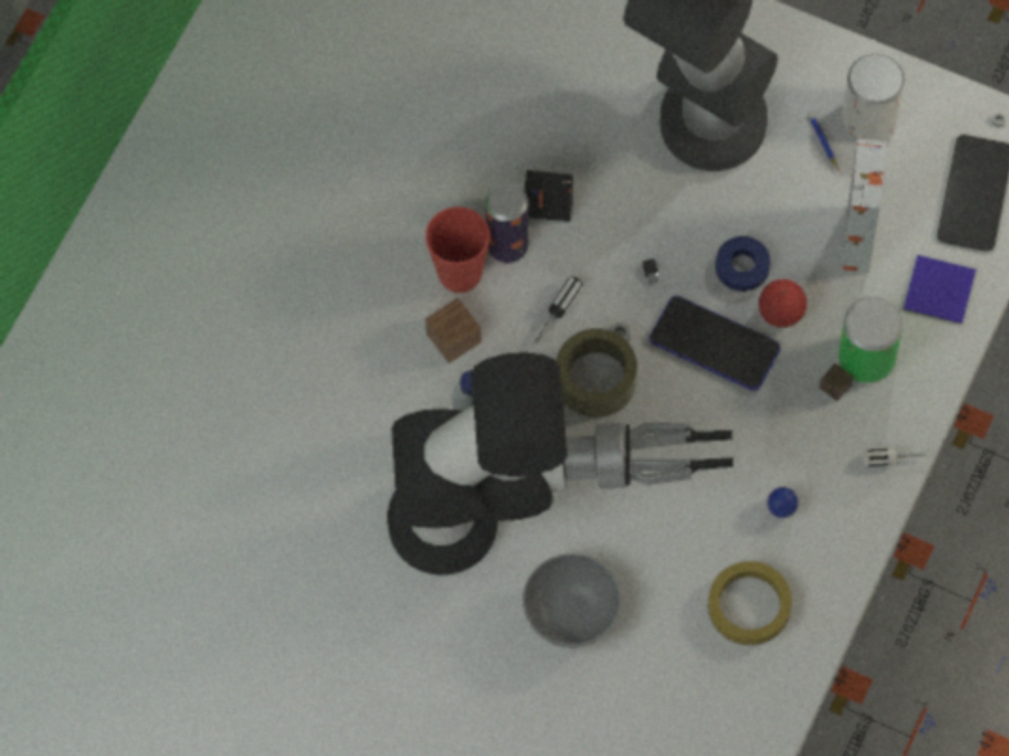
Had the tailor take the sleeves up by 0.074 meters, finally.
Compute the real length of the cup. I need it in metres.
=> 0.1 meters
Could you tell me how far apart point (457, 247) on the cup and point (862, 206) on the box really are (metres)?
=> 0.5 meters
